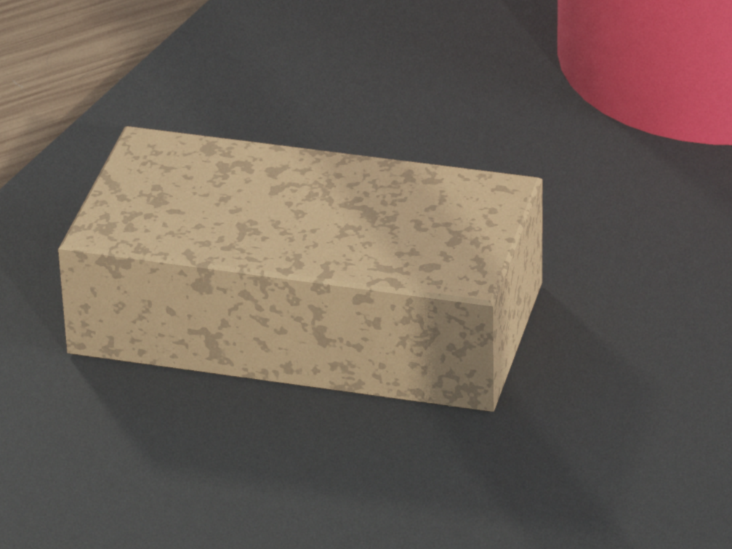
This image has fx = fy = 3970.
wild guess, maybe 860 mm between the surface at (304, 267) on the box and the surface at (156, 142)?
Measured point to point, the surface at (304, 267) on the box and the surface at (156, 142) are 57 mm apart.
